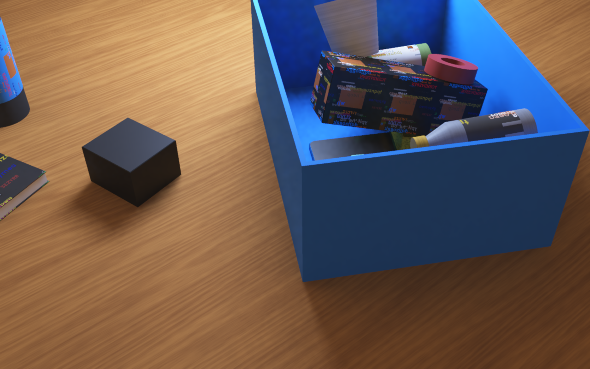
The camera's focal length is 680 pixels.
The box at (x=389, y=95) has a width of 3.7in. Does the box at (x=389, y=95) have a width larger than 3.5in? Yes
